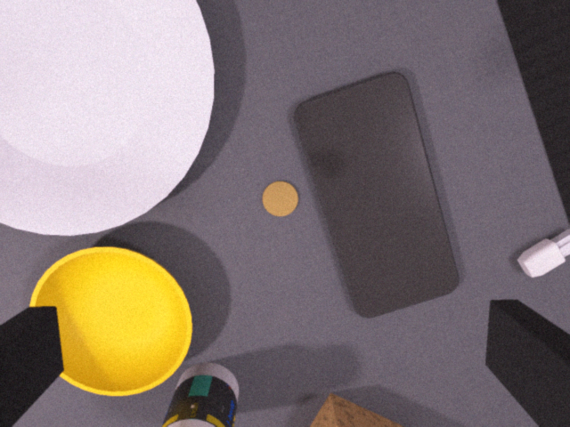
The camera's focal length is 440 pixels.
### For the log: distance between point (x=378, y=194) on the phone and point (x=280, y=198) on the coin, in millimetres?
62 mm

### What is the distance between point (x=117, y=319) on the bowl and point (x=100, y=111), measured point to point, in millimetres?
136 mm

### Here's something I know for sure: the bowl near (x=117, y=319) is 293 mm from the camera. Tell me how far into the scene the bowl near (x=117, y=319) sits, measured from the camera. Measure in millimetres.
293 mm

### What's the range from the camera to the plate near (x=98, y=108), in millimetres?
263 mm

